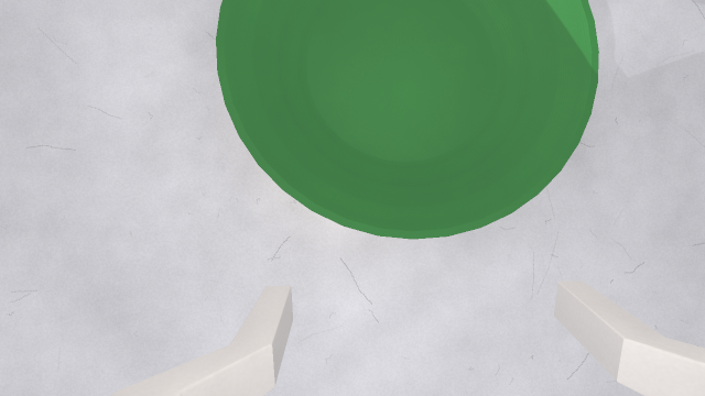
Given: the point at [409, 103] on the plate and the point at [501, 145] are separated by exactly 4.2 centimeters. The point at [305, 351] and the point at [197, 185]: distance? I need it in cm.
I get 8.2 centimetres.
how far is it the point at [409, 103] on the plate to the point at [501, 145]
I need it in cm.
It comes to 4.2 centimetres.
